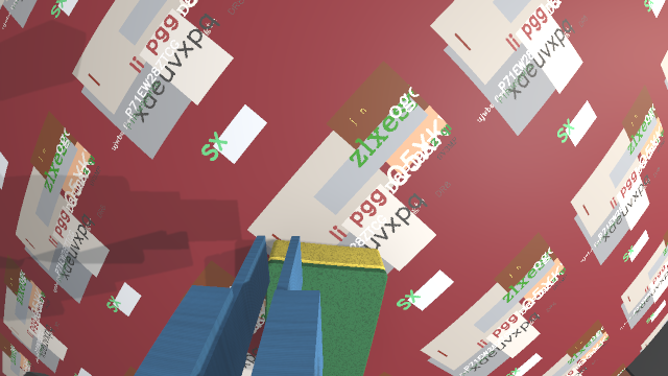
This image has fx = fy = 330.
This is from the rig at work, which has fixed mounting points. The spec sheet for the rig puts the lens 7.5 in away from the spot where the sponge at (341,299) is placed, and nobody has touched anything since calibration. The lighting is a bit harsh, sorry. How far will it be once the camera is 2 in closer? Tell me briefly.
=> That would be 5.5 in.
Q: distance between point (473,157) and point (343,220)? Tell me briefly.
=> I get 3.8 in.
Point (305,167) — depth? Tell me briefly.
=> The depth is 7.9 in.
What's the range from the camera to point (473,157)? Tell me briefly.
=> The camera is 8 in from point (473,157).
